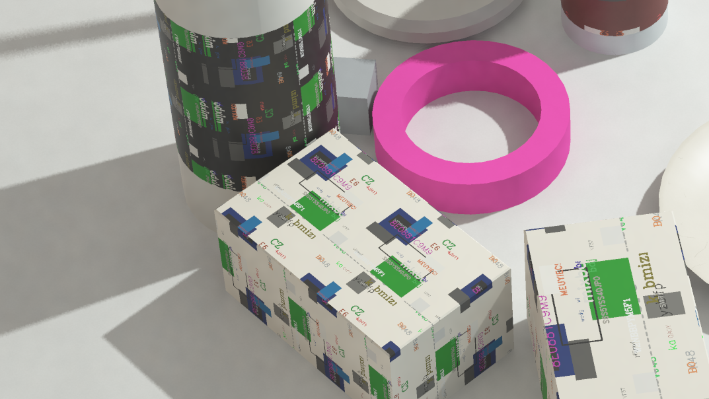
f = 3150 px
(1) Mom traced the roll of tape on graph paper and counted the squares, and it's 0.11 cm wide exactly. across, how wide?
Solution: I think there's been a mix-up: it looks like 0.11 meters, not 0.11 cm.
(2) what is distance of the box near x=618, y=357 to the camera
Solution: about 1.52 meters
